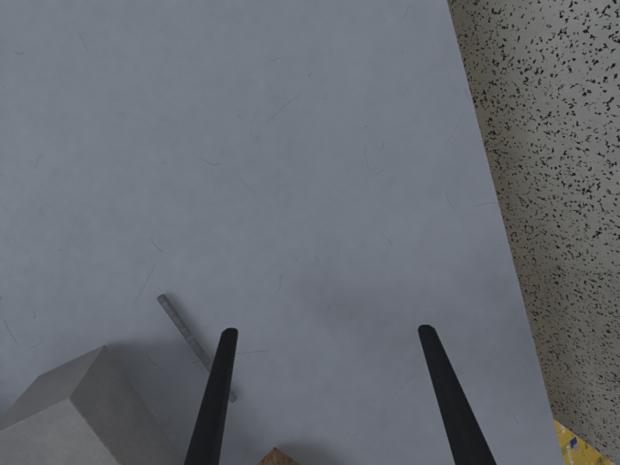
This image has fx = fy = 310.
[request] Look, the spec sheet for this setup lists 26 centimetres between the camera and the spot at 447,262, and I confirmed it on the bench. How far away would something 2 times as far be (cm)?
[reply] 52
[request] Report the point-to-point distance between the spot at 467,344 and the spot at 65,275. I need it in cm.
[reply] 31.3
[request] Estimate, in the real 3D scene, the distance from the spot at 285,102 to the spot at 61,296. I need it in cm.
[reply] 18.1
